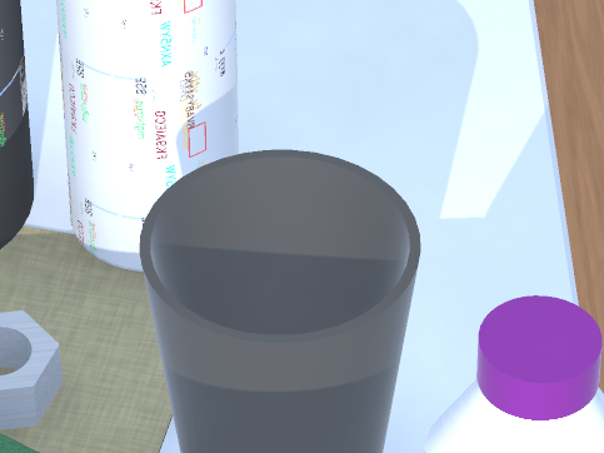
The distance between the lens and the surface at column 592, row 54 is 237 cm.
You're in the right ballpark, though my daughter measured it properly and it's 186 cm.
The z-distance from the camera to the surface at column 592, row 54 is 186 cm.
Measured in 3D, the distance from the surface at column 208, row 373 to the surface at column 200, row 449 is 3 cm.
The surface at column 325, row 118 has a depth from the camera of 87 cm.
